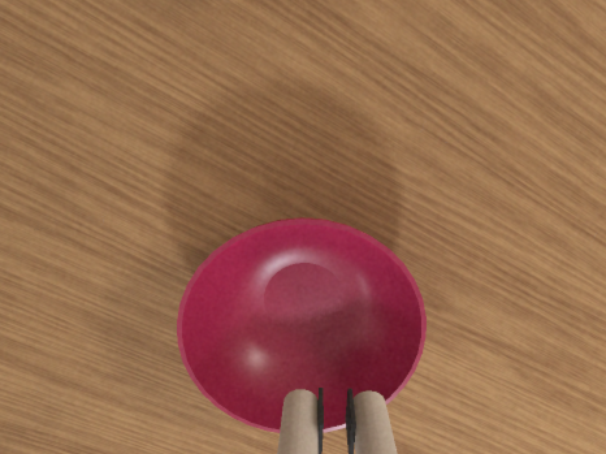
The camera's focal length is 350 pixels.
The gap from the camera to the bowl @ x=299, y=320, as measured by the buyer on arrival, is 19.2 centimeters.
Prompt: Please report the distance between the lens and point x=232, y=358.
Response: 18 centimeters

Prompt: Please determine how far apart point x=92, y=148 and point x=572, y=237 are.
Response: 24.8 centimeters

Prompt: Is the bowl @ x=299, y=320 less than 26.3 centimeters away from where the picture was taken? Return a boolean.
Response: true

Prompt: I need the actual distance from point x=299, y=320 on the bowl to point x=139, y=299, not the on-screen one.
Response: 8.7 centimeters

